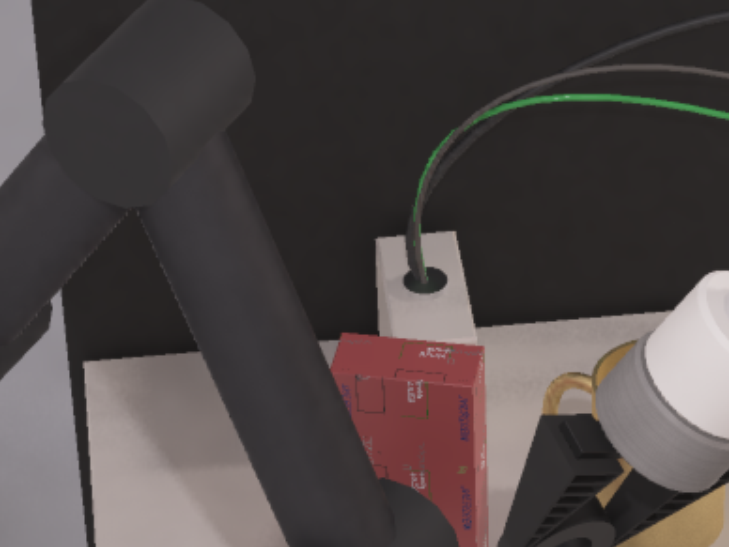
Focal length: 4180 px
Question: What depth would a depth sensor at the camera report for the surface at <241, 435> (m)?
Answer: 2.29

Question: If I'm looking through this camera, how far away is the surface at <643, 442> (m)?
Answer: 2.08

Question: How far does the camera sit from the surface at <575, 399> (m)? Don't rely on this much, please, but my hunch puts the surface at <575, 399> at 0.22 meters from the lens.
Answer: 2.65

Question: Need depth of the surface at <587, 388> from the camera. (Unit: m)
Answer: 2.52

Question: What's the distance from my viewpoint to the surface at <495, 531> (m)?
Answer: 2.56

